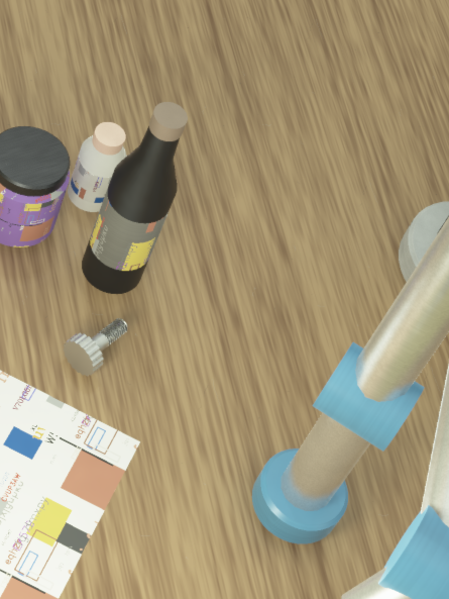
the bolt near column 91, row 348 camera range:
1.46 m
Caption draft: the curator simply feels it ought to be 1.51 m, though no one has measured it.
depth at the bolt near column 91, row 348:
1.46 m
